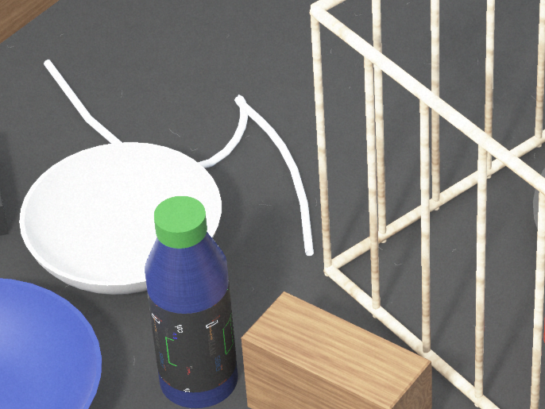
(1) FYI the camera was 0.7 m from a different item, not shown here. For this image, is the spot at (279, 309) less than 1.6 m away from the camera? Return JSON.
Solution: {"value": true}
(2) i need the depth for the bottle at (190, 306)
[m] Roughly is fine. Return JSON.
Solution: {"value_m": 1.3}
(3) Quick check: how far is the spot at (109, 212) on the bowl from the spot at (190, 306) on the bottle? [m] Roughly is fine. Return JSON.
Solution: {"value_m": 0.2}
